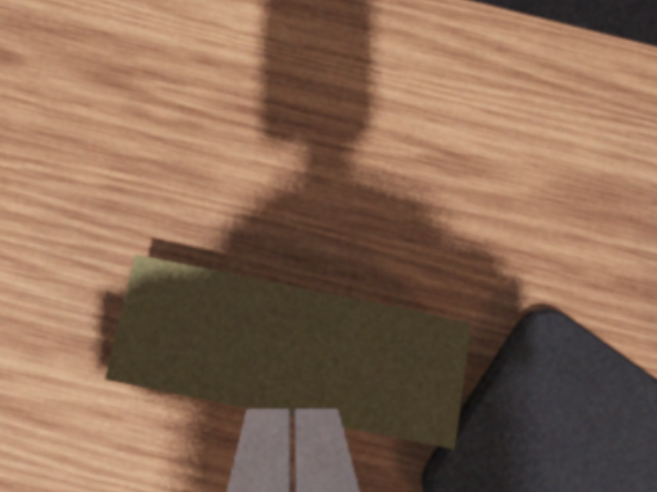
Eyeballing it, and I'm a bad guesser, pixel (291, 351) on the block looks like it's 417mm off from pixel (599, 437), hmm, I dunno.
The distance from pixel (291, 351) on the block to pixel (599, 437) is 105mm.
